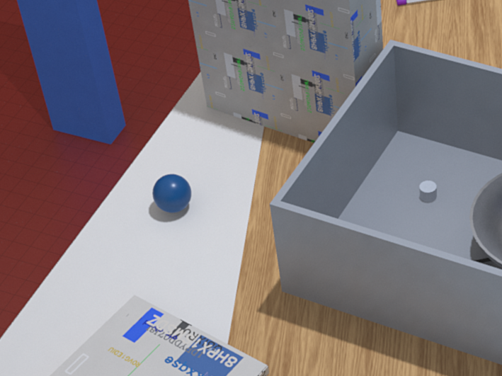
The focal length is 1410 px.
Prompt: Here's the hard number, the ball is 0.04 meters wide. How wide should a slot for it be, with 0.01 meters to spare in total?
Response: 0.05 meters

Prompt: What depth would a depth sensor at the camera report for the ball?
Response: roughly 1.49 meters

